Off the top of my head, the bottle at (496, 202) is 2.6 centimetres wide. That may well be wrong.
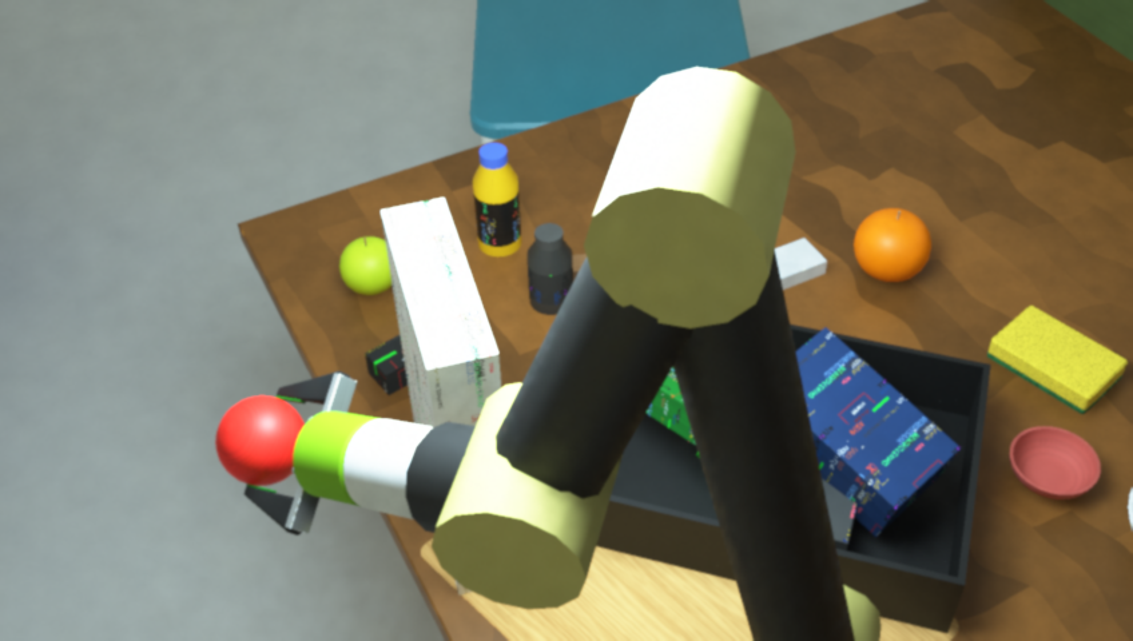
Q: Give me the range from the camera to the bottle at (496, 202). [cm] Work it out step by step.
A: True span ≈ 4.9 cm
Opposite edges: (475, 201), (519, 198)
Span in pixels = √((519 - 475)² + (201 - 198)²) = 44 px
Focal length ≈ 1310 px
Distance = focal length × true span / span in pixels = 1310 × 4.9 / 44 = 145.9 cm
